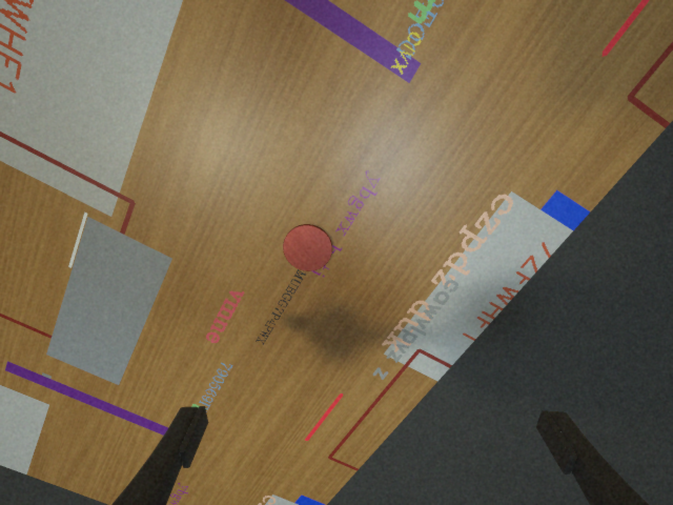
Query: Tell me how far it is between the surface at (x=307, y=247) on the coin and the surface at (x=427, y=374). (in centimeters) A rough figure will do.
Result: 9cm
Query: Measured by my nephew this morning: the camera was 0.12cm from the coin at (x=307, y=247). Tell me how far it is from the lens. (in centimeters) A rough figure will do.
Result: 0.12cm can't be right. It looks like about 16cm.
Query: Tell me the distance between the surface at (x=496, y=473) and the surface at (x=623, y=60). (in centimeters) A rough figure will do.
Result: 22cm
